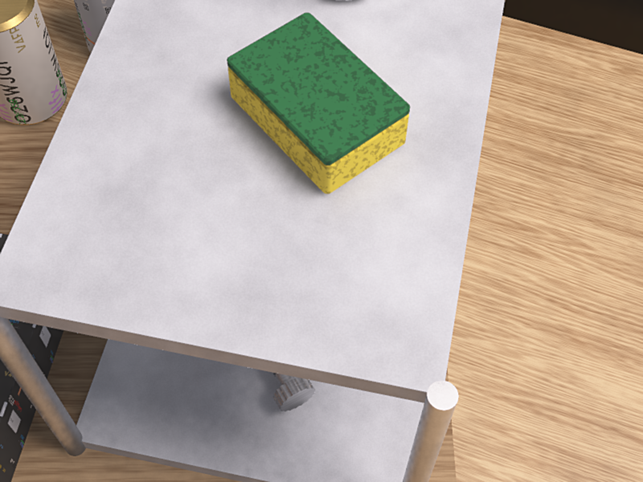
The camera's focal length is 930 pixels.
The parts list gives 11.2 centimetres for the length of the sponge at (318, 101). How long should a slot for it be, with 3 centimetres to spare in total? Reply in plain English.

That comes to 14.2 centimetres.

